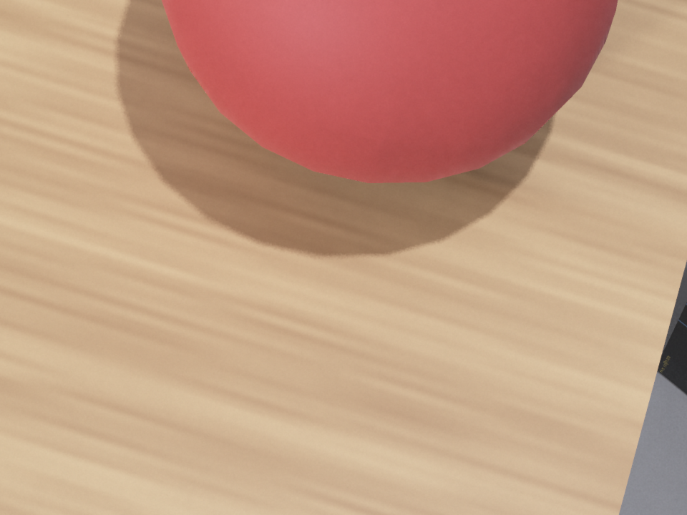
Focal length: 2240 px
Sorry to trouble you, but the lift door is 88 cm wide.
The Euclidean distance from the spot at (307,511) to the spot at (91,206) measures 5.5 cm.
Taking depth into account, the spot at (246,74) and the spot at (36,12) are 5.6 cm apart.
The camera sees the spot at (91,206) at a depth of 31.8 cm.
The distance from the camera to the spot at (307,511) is 29.9 cm.
